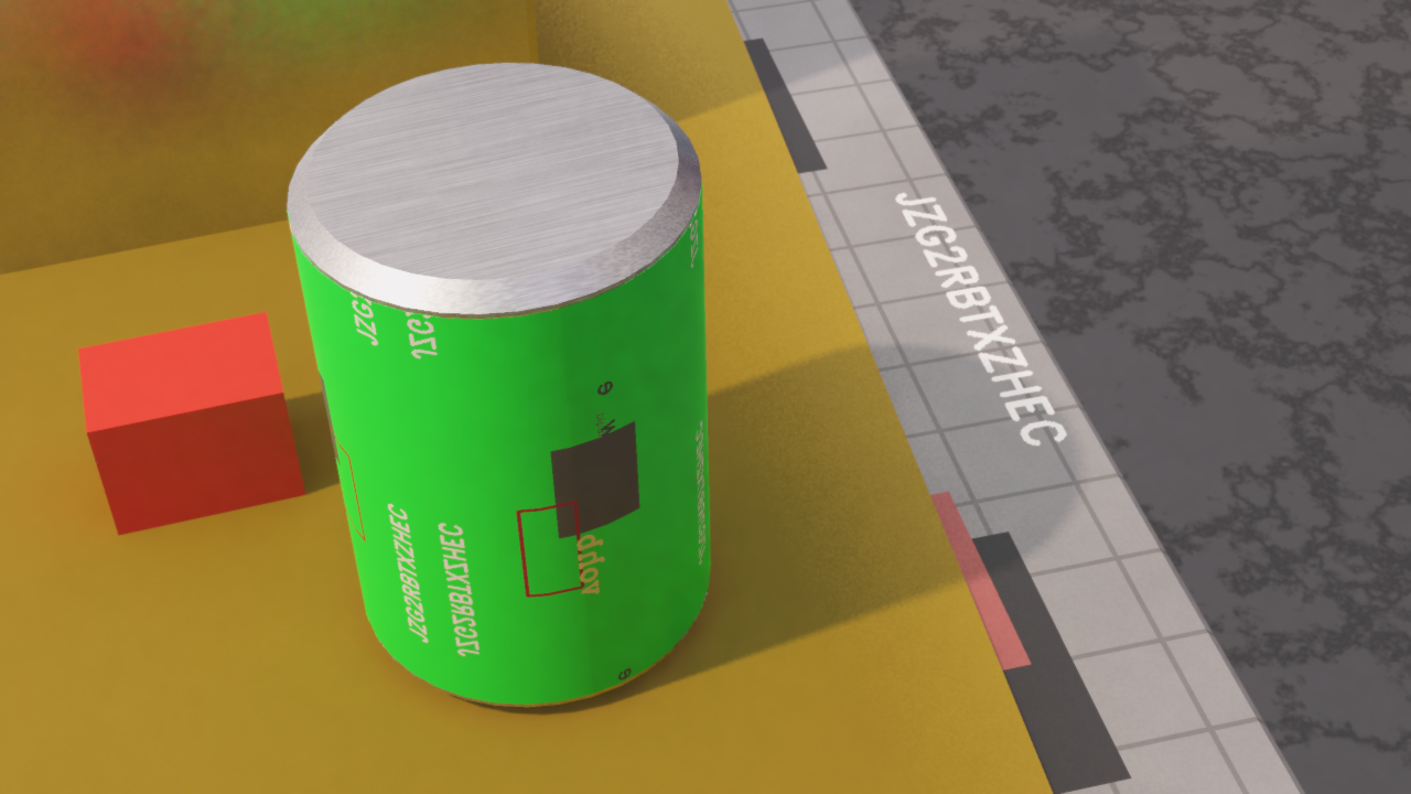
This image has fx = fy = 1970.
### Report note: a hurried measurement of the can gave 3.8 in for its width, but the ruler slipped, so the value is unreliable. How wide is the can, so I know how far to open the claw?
2.8 in

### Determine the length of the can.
5 in

